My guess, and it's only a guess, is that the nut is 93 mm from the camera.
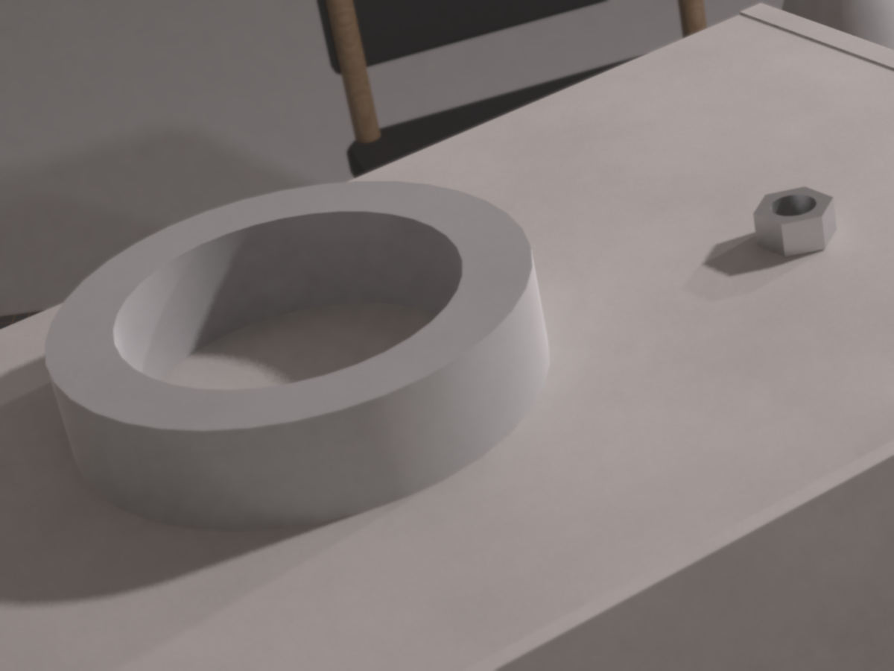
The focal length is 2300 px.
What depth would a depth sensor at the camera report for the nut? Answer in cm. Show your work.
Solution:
Real size ≈ 1.8 cm
Edges: (755, 229), (834, 214)
Apparent size = √((834 - 755)² + (229 - 214)²) = 80 px
Distance from the camera = focal length · real size / apparent size = 2300 · 1.8 / 80 = 51.8 cm
